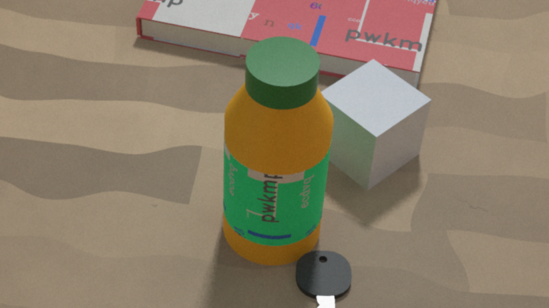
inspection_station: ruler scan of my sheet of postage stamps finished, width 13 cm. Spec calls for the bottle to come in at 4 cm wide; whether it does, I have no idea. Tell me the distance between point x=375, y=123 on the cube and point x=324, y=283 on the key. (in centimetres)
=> ~8.1 cm
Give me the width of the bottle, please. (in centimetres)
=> ~4.5 cm
